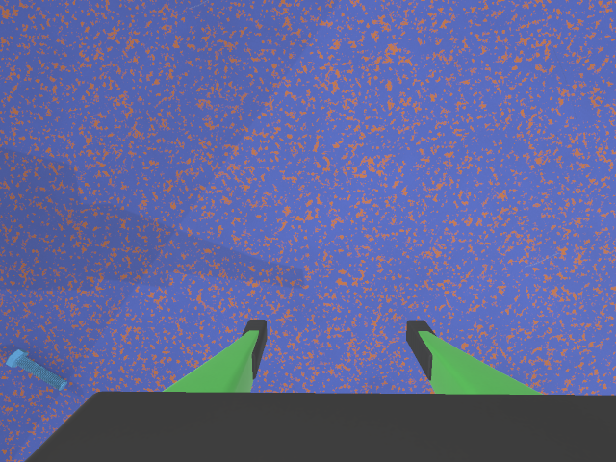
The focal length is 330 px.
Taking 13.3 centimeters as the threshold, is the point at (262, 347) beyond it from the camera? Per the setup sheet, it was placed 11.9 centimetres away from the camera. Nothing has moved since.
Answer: no
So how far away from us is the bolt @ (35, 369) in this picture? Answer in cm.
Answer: 16.8
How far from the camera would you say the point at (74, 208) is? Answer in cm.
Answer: 16.6
